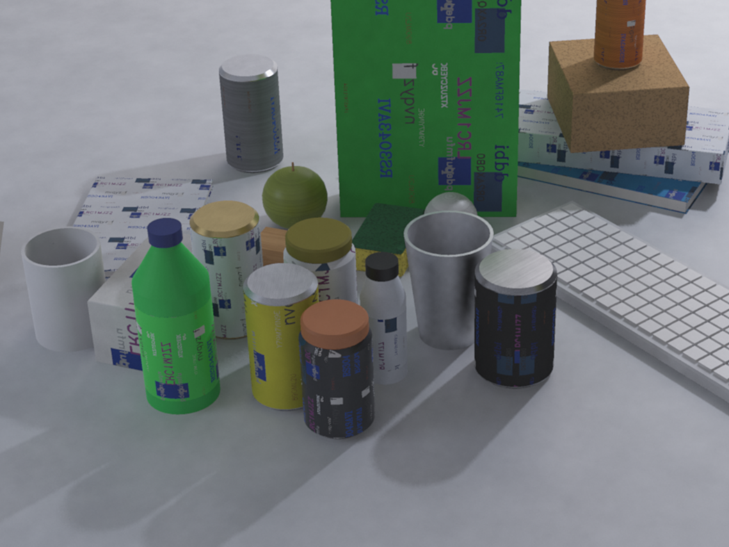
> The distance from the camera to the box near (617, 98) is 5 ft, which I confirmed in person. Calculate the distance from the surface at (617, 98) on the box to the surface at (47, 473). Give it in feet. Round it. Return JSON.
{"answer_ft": 2}
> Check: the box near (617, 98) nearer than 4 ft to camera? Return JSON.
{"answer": false}
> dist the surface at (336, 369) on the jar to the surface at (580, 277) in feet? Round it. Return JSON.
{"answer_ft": 1}
